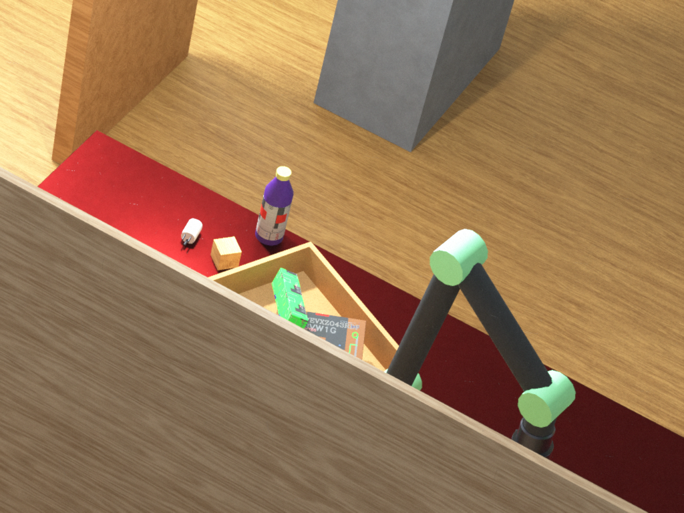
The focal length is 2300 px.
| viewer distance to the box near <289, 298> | 4.54 m |
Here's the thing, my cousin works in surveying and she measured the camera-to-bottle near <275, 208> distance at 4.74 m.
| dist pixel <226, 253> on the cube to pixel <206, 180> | 1.3 m |
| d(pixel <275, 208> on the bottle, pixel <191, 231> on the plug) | 0.18 m |
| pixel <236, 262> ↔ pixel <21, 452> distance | 0.62 m |
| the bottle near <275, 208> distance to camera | 4.74 m |
